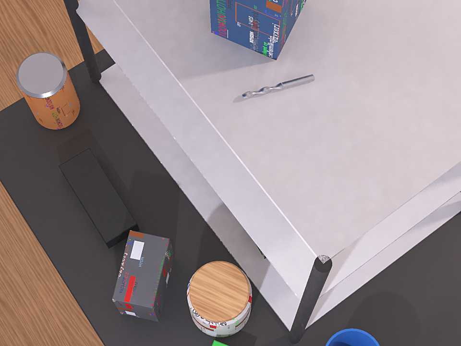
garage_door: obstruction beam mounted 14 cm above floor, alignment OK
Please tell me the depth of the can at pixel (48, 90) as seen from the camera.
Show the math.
Actual size ≈ 6.4 cm
Opposite edges: (26, 101), (70, 79)
Apparent size = √((70 − 26)² + (101 − 79)²) = 49 px
Focal length ≈ 970 px
Distance = focal length × actual size / apparent size = 970 × 6.4 / 49 = 126.7 cm
